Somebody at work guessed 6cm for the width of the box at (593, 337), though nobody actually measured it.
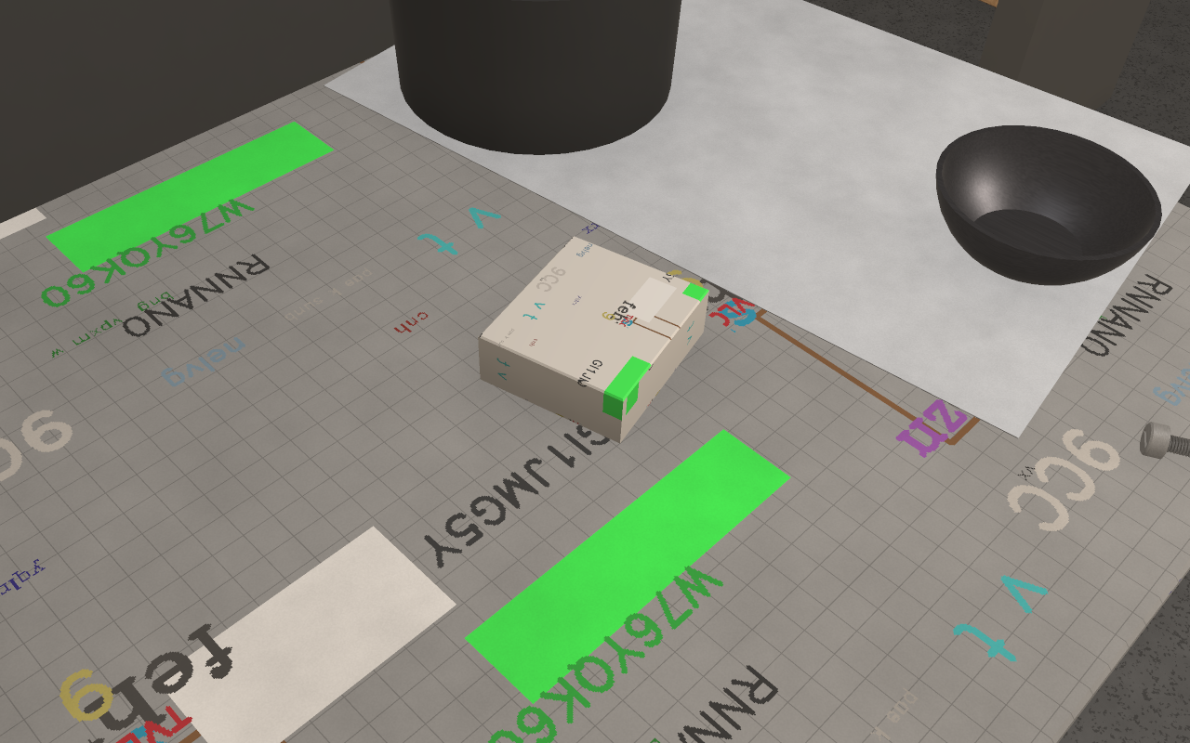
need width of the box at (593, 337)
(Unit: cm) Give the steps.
Depth ~ 52.7 cm
Edge pixels: (515, 298), (673, 371)
Size in the image = sqrt((673 - 515)**2 + (371 - 298)**2) = 174 px
Focal length ~ 1160 px
Real size = depth * size in the image / focal length = 52.7 * 174 / 1160 = 7.9 cm
